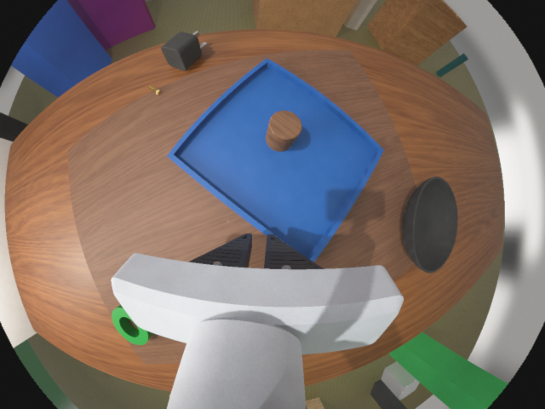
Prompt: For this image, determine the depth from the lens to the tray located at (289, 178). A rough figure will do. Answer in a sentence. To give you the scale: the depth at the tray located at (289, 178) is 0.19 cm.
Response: About 0.19 metres, going by the photo. Is 0.19 cm a typo?

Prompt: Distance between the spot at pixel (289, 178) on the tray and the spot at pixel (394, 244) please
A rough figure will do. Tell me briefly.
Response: Looks like 0.17 metres.

